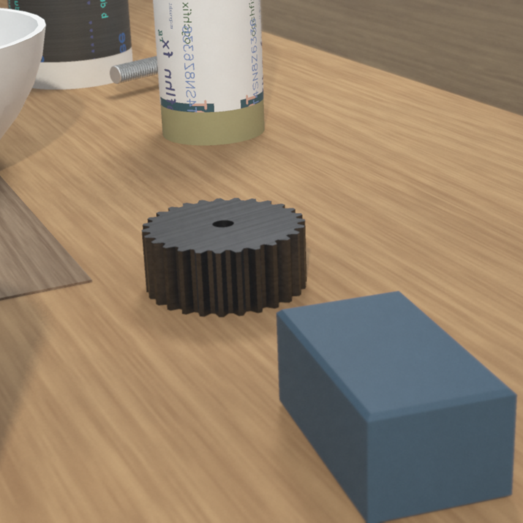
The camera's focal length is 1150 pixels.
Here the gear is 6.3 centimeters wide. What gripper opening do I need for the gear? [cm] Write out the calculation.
True size ~ 6.3 cm, as given
Answer: 6.3 cm
